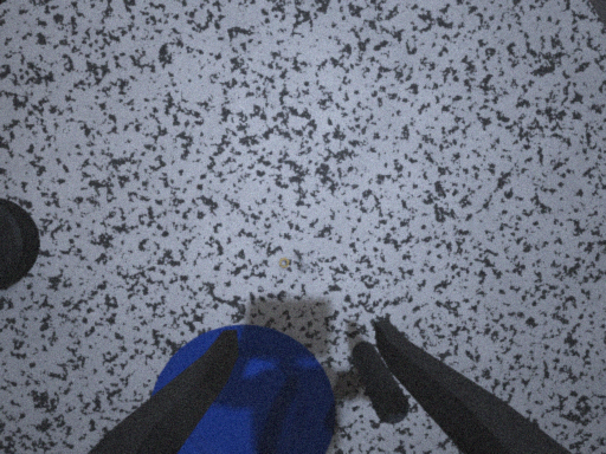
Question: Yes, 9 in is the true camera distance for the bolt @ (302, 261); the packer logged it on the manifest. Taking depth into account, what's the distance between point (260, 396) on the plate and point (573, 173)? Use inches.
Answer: 13.9

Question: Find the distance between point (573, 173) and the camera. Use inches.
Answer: 9.5

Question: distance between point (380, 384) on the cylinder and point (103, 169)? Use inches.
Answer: 11.1

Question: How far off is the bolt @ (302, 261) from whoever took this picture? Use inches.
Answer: 9

